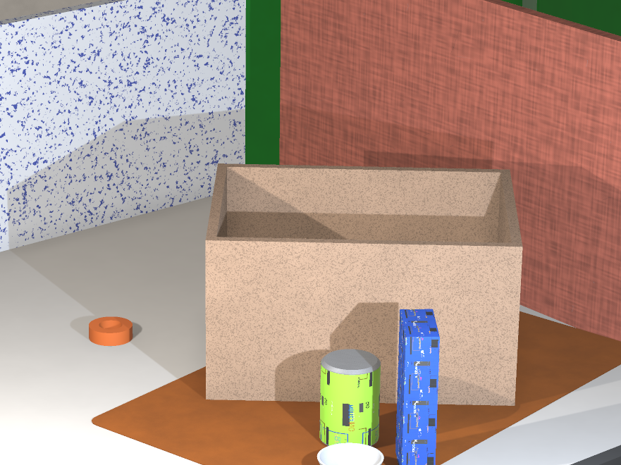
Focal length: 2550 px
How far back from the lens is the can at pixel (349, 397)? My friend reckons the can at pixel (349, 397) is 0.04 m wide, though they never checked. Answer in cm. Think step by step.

Real size ≈ 7.3 cm
Opposite edges: (320, 397), (379, 398)
Apparent size = √((379 − 320)² + (398 − 397)²) = 59 px
Depth = focal length × real size / apparent size = 2550 × 7.3 / 59 = 315.5 cm
